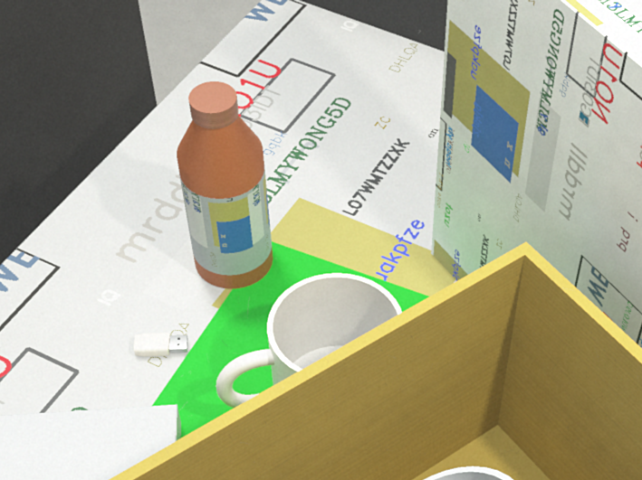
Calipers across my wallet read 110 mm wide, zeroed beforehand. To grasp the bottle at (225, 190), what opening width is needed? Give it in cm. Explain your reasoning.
Depth: about 78.4 cm
Edge pixels: (182, 188), (265, 181)
Apparent size = sqrt((265 - 182)^2 + (188 - 181)^2) = 83 px
Focal length: about 1190 px
Actual size = depth * apparent size / focal length = 78.4 * 83 / 1190 = 5.5 cm
